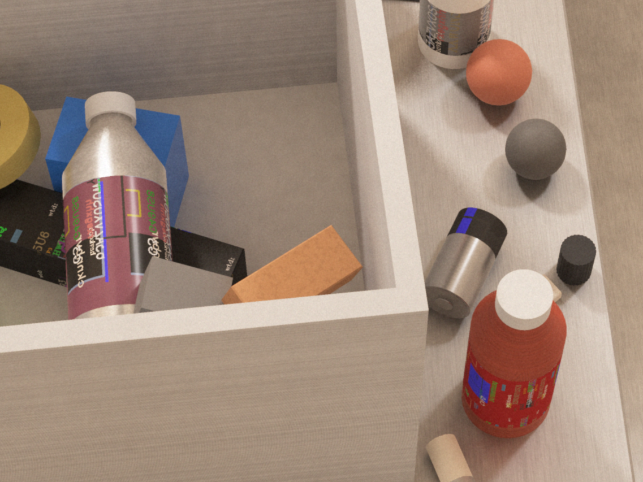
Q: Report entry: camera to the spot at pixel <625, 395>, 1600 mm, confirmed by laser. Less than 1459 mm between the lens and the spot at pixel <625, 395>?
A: No.
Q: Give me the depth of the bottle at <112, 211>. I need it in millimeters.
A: 794 mm.
